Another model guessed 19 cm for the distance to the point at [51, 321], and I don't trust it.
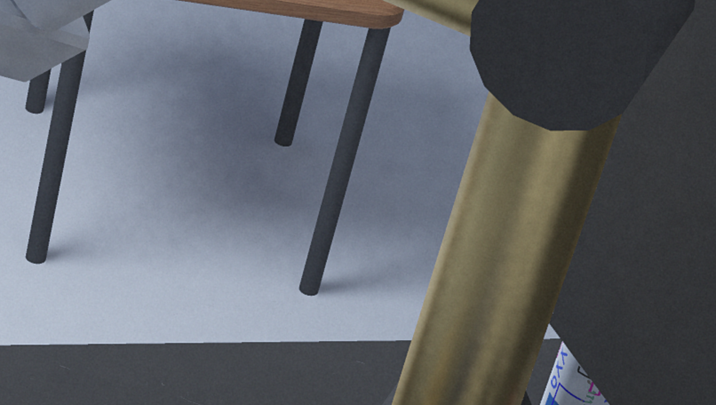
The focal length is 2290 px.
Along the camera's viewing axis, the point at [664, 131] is 133 cm out.
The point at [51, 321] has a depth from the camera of 298 cm.
